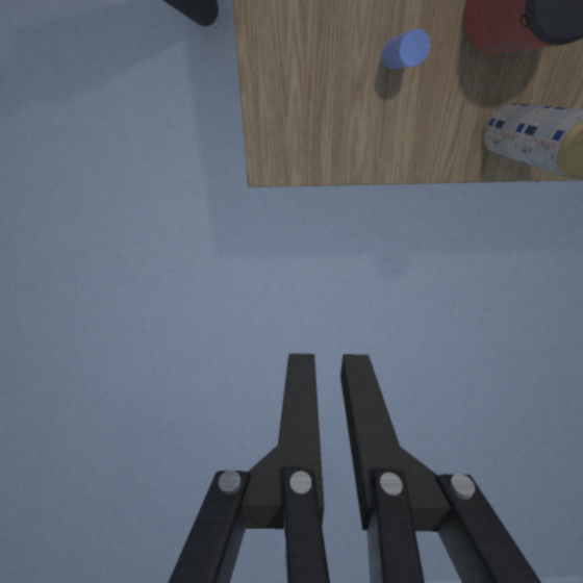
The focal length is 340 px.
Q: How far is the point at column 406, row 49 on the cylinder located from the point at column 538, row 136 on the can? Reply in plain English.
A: I'd say 14.4 centimetres.
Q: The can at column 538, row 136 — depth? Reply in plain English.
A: 31 centimetres.
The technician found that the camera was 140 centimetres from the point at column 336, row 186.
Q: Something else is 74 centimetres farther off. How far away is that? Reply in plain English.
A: That would be 214 centimetres.
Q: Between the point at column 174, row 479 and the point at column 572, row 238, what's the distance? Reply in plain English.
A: I get 282.8 centimetres.
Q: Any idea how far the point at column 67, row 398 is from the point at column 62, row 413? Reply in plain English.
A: I get 15.5 centimetres.
